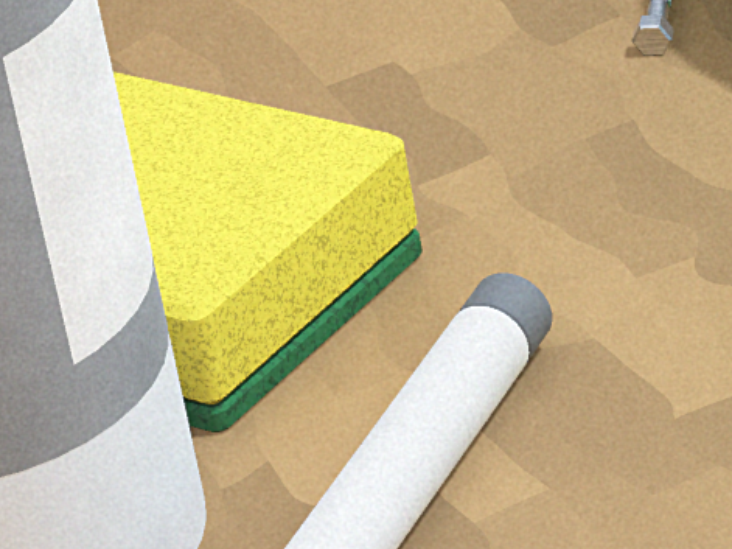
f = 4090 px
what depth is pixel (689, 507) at 75.8 cm
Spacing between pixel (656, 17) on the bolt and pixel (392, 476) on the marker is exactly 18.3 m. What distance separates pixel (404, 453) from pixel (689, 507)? 5.3 cm
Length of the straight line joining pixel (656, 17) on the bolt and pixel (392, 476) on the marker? It looks closer to 18.3 cm, so I'd double-check that 18.3 m.
